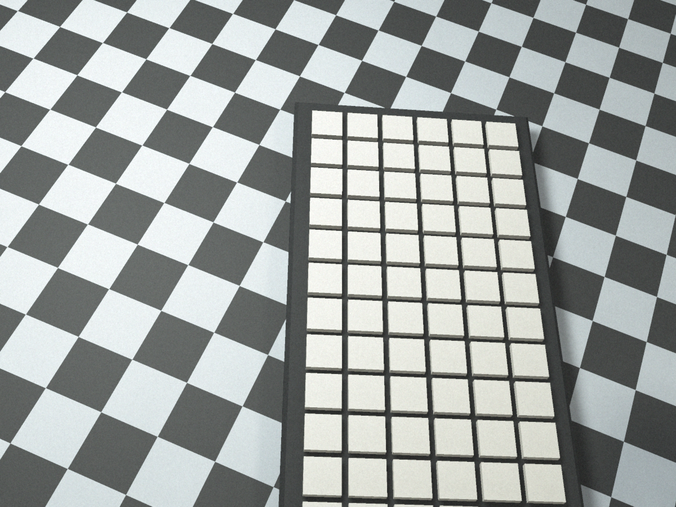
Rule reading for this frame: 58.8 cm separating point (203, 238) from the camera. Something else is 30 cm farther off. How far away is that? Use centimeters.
88.8 cm
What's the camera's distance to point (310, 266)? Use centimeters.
55.8 cm
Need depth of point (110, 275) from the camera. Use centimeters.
56.7 cm
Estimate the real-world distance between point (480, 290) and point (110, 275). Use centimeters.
24.3 cm
